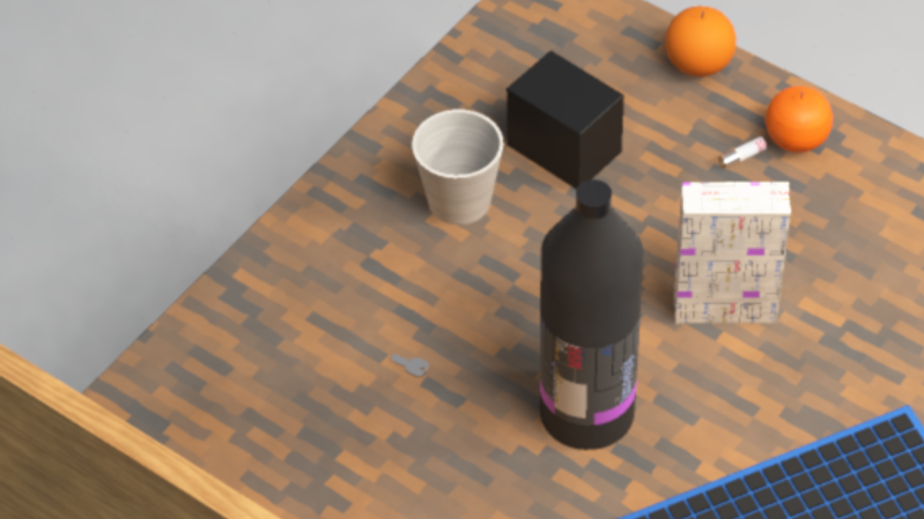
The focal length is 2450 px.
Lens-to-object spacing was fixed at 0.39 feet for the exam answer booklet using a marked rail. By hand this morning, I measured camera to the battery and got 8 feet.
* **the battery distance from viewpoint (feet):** 8
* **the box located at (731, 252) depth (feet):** 7
